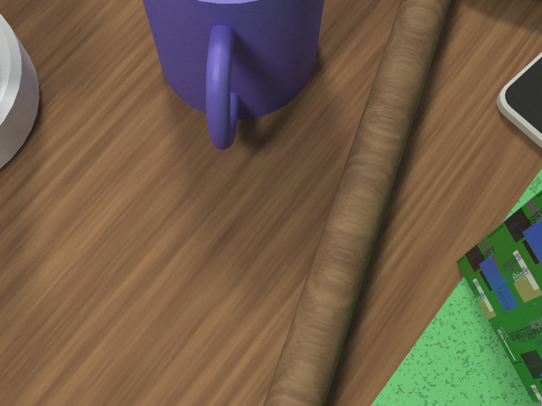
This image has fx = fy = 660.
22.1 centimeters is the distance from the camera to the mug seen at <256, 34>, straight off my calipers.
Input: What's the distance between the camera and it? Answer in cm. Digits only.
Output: 22.1
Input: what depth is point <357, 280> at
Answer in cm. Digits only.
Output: 24.1
